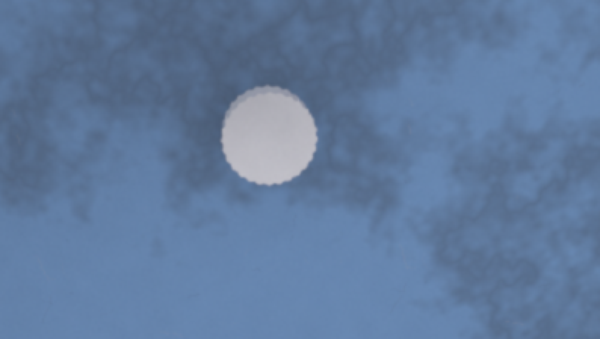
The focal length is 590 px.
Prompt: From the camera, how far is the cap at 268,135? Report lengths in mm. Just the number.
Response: 272

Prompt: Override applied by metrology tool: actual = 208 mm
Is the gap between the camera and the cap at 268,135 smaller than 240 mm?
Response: yes

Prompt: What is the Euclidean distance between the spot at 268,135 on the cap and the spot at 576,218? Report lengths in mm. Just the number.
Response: 132

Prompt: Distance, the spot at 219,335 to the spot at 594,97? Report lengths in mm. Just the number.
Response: 174

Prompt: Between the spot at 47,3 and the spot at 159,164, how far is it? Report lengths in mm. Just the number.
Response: 69

